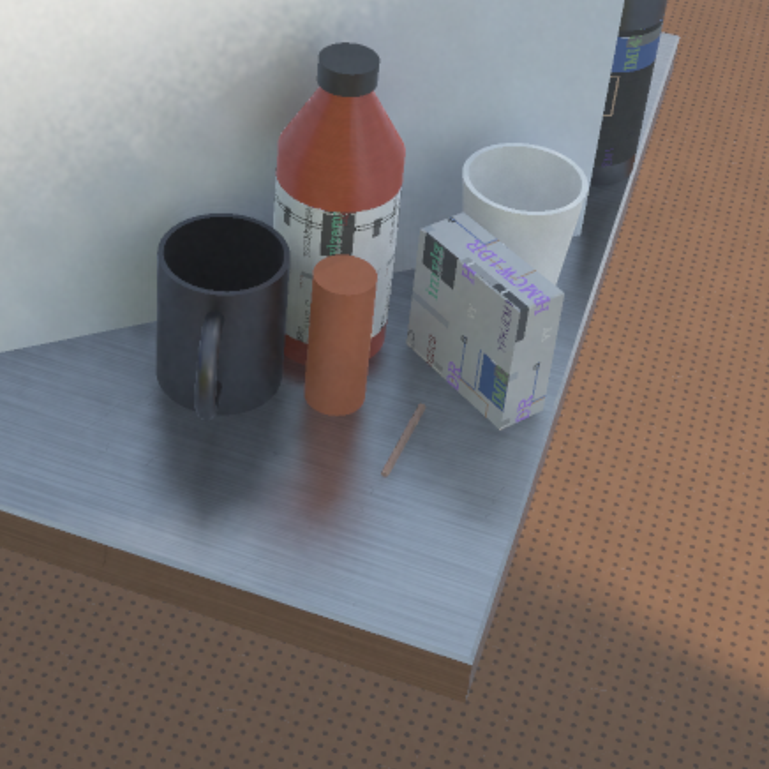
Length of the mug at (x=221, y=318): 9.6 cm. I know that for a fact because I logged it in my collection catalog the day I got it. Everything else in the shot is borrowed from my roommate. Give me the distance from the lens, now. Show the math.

True size ~ 9.6 cm (your figure)
Edges: (221, 413), (224, 214)
Size in the image = sqrt((224 - 221)**2 + (413 - 214)**2) = 199 px
Focal length ~ 1670 px
Depth = focal length * true size / size in the image = 1670 * 9.6 / 199 = 80.6 cm
